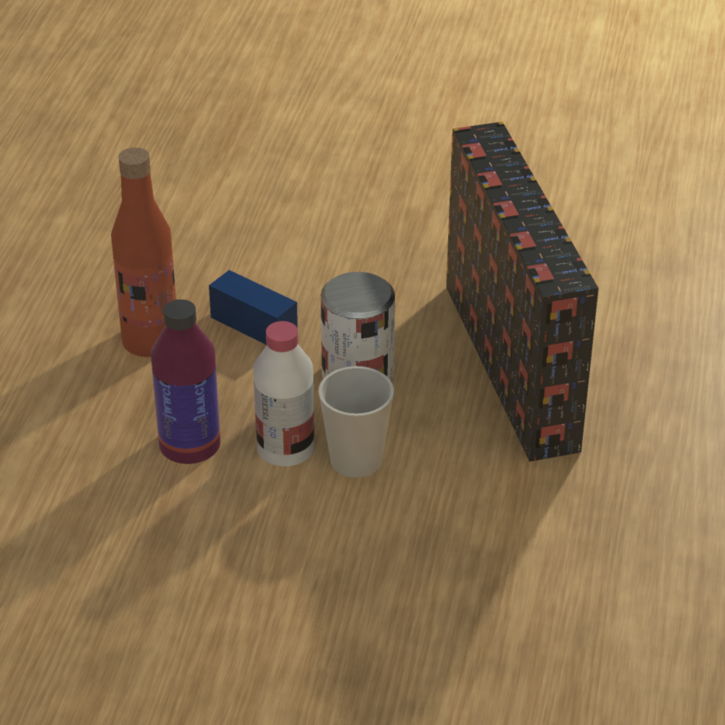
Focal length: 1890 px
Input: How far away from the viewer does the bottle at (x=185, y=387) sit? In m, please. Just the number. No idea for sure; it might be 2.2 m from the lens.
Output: 1.79
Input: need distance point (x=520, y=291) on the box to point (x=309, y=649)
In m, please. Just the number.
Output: 0.39
